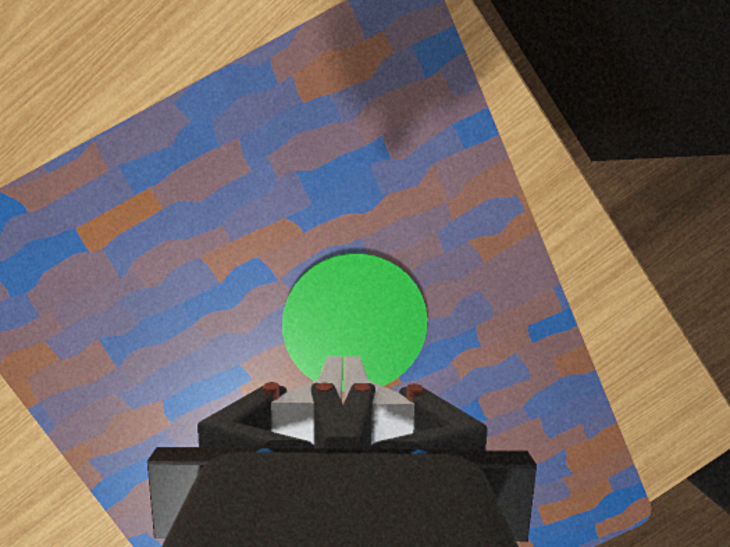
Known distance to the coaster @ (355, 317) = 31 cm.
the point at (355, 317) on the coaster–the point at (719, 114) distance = 75.2 cm
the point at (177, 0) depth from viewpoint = 25.8 cm
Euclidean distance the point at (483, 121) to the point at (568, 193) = 8.1 cm
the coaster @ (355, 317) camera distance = 31 cm
